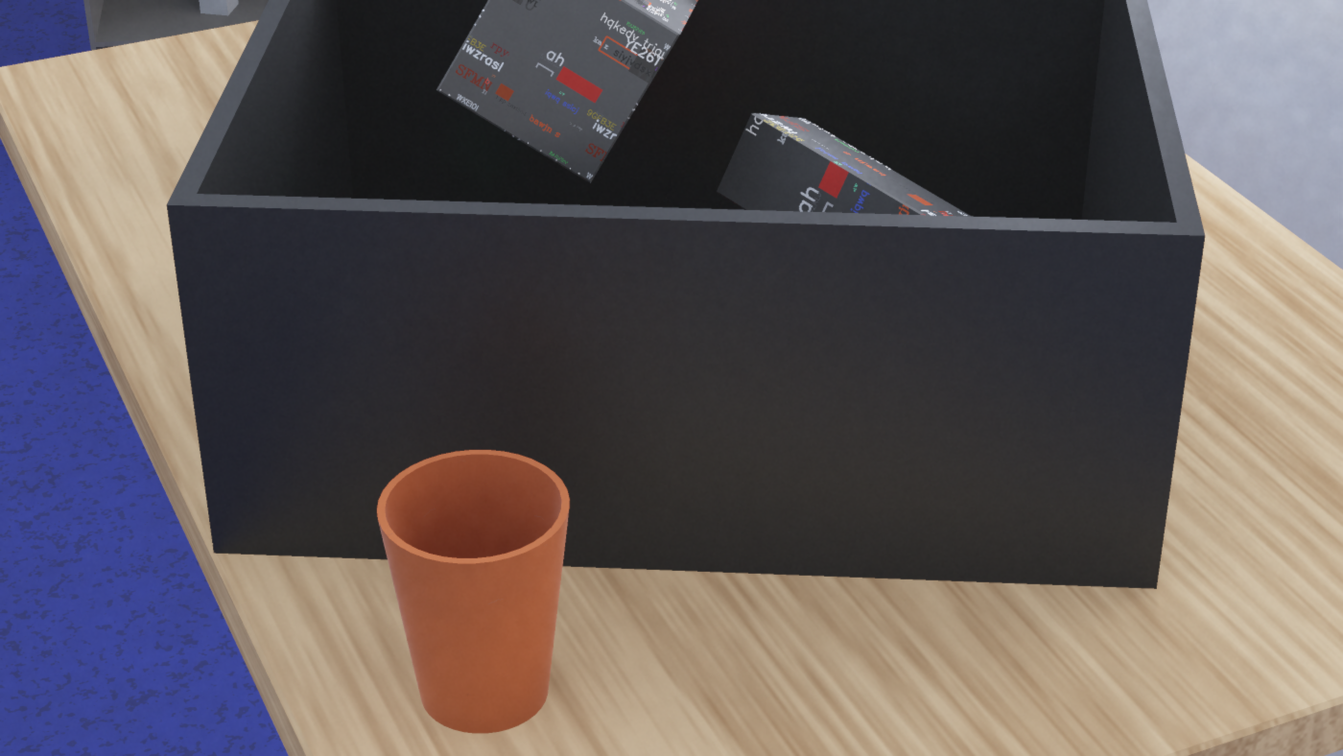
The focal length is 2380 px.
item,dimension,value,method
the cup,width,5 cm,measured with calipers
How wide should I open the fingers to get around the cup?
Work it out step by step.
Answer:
Actual size ≈ 5.0 cm (given)
So the width is 5.0 cm.
